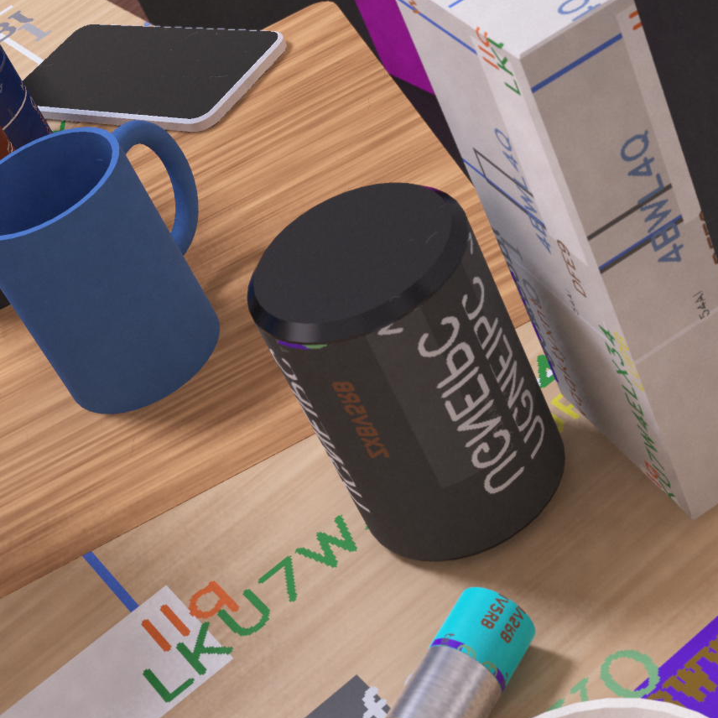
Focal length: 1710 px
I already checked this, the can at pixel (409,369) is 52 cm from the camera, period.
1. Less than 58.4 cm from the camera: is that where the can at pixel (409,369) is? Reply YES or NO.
YES.
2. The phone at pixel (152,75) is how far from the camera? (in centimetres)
90.5 cm.
